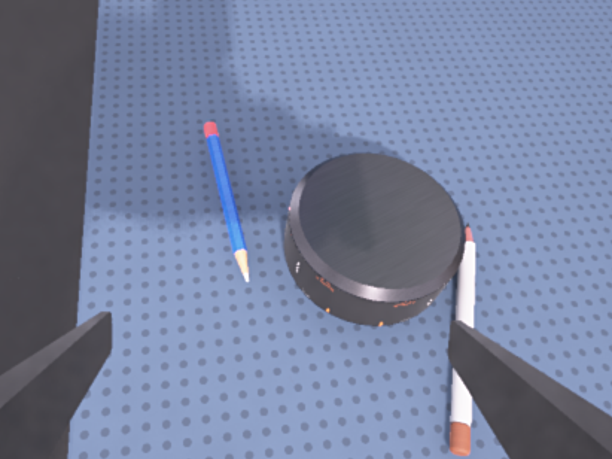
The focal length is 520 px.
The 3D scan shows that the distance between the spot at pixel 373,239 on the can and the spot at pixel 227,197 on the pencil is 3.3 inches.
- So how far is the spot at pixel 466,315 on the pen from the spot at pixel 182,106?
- 8 inches.
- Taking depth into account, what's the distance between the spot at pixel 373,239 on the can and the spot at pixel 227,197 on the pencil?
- 3.3 inches.
